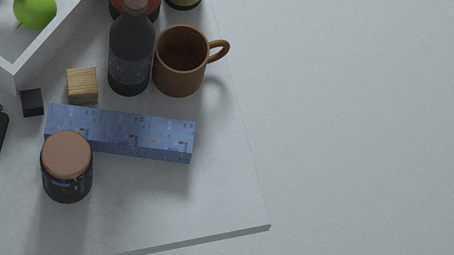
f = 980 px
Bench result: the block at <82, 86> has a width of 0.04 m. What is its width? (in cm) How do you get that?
True size ≈ 4.0 cm (given)
There's nothing to calculate: the width is 4.0 cm.
